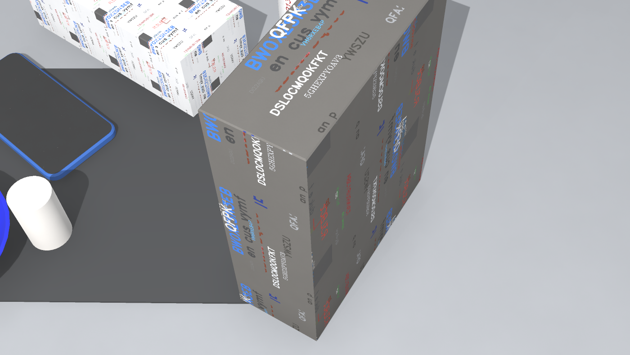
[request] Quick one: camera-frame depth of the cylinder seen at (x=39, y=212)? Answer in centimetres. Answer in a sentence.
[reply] Measured from the camera, the cylinder seen at (x=39, y=212) is 55.4cm away.
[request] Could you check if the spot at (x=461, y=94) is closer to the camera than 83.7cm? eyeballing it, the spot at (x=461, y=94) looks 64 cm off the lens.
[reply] yes
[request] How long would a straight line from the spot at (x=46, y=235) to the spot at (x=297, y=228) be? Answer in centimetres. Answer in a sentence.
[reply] The distance from the spot at (x=46, y=235) to the spot at (x=297, y=228) is 24.2cm.
